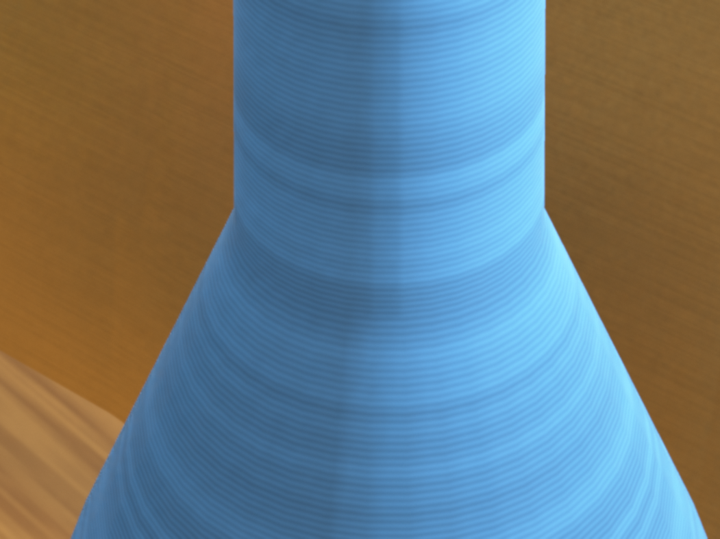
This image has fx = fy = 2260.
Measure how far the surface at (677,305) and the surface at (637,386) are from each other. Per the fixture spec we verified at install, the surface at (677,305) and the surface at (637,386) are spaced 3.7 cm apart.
3.7 cm
